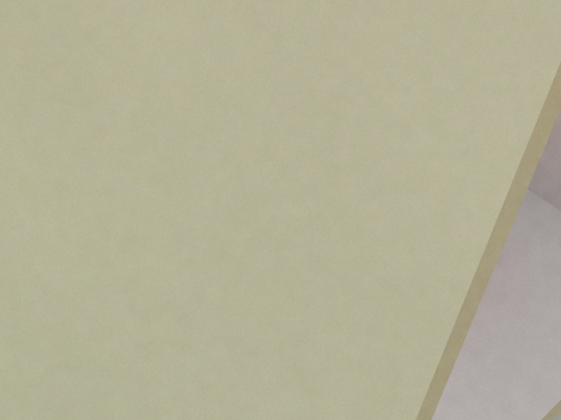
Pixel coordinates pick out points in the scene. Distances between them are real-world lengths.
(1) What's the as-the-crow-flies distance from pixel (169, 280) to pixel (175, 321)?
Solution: 1.3 cm
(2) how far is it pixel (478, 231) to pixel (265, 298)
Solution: 7.5 cm
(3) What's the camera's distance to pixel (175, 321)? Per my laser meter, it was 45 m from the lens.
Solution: That 45 m doesn't fit this picture. I'd estimate 44.9 cm.
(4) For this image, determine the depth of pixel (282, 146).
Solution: 39.4 cm
